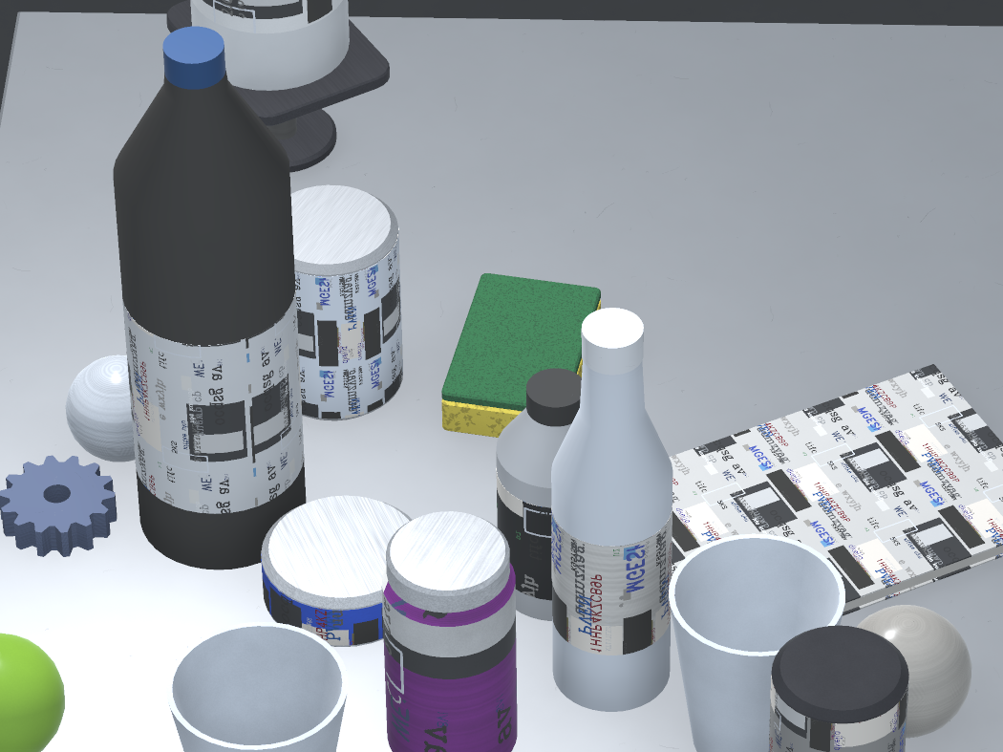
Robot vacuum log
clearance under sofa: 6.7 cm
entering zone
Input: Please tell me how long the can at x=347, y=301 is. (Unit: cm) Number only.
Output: 13
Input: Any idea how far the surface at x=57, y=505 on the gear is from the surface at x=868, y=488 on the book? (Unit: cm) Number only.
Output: 43
